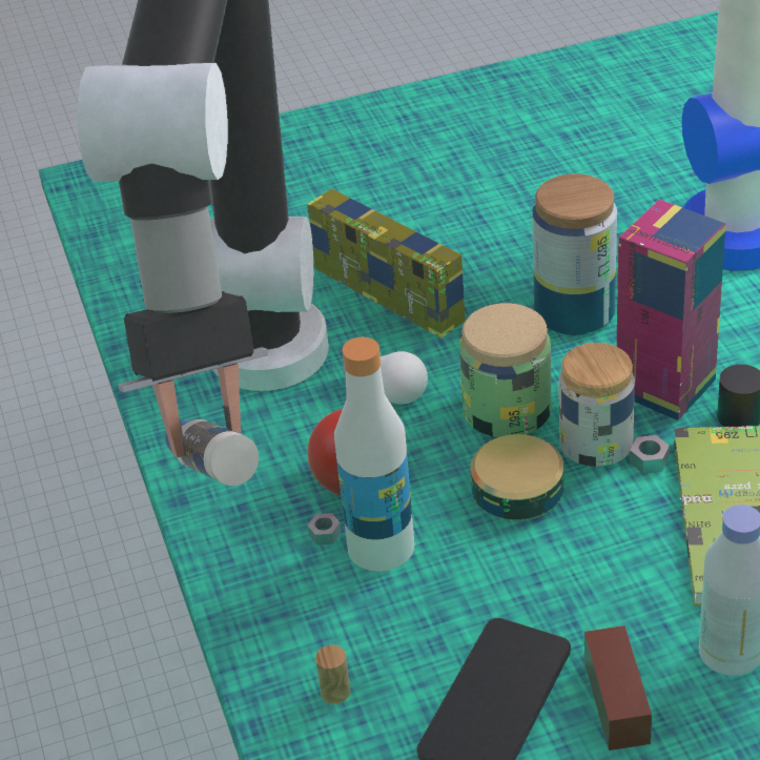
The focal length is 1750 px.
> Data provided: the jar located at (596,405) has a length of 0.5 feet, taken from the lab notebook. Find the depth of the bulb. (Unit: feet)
7.3 feet
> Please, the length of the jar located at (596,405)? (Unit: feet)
0.5 feet
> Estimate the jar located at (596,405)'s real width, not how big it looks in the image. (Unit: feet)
0.3 feet
